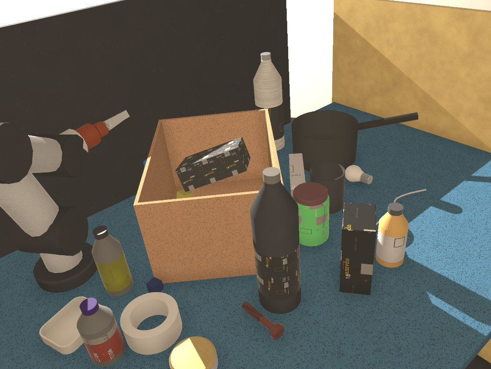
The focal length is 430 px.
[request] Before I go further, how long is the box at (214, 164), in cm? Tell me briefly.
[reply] 17.9cm or so.
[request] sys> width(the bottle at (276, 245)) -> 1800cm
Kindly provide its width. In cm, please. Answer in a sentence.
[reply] I think there's been a mix-up: it looks like 8.3cm, not 1800cm.
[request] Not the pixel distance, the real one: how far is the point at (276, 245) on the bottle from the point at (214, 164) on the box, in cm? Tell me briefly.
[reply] Approximately 32.1cm.
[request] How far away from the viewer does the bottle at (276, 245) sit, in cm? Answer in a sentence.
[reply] It's about 77.4cm away.
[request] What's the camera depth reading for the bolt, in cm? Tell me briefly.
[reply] About 83.4cm from the camera.
